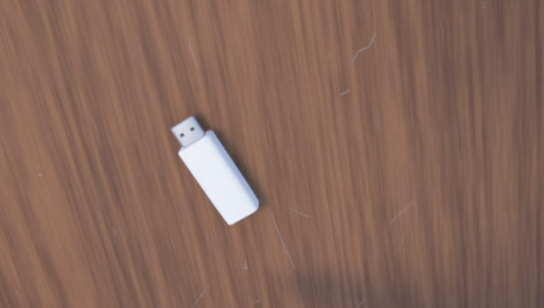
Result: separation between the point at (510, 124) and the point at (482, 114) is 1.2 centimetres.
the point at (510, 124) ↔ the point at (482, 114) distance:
1.2 centimetres
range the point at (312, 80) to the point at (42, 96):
10.2 centimetres
